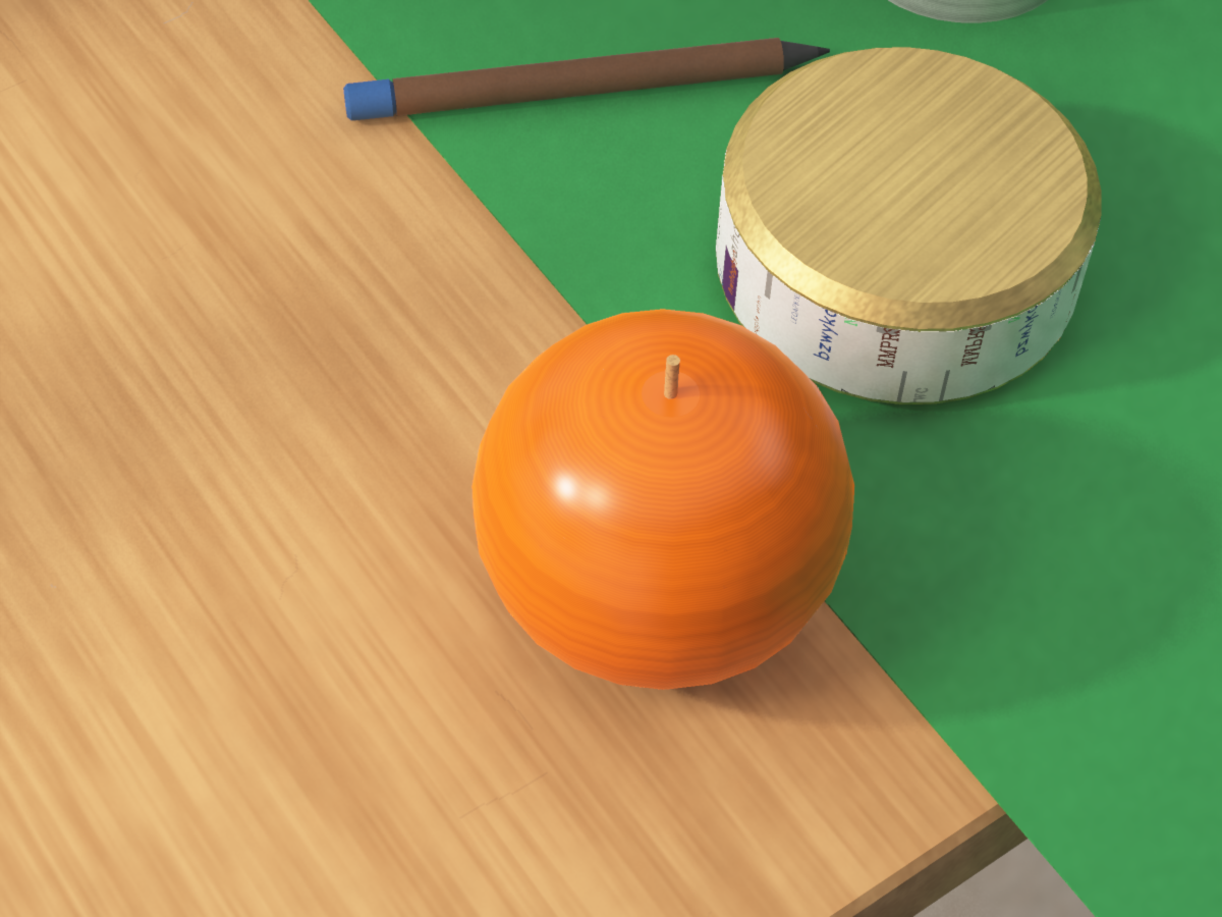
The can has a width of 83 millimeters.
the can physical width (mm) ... 83
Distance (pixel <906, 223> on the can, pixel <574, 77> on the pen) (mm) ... 105
